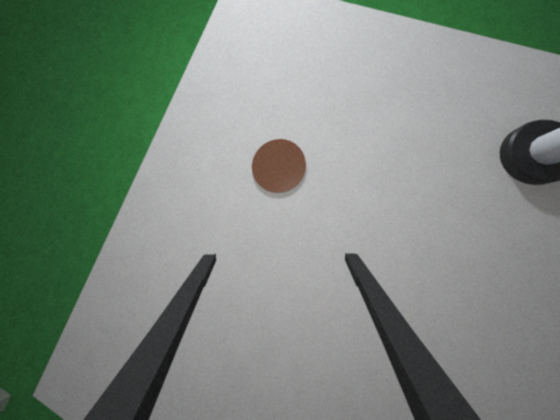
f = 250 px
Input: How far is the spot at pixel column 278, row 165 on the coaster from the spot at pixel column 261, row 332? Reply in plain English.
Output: The Euclidean distance from the spot at pixel column 278, row 165 on the coaster to the spot at pixel column 261, row 332 measures 10.7 inches.
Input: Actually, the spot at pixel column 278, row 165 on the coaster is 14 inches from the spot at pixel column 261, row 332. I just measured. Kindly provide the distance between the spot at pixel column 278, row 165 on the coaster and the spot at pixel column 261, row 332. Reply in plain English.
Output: The straight-line distance between the spot at pixel column 278, row 165 on the coaster and the spot at pixel column 261, row 332 is 14 inches.
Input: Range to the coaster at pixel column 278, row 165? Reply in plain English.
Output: The coaster at pixel column 278, row 165 is at a depth of 21.3 inches.
